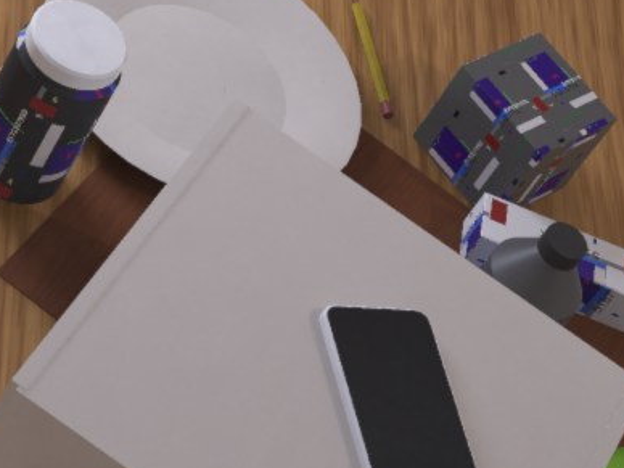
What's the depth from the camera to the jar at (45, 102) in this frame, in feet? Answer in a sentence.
The distance from the camera to the jar at (45, 102) is 5.6 feet.

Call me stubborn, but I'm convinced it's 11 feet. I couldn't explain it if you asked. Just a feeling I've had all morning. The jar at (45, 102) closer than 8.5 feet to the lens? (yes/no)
Yes

